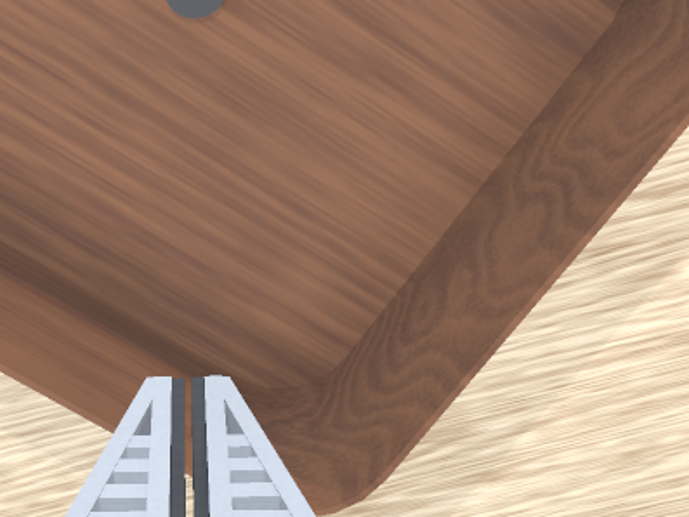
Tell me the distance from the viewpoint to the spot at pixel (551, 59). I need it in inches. The spot at pixel (551, 59) sits about 15.3 inches away.
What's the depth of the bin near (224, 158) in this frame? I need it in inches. Estimated at 15.1 inches.
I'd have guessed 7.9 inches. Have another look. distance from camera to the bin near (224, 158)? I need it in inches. I'd estimate 15.1 inches.
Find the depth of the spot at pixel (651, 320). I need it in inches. Depth: 17.5 inches.
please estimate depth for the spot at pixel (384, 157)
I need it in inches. It's 15.5 inches away.
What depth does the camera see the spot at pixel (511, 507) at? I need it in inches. Roughly 18.6 inches.
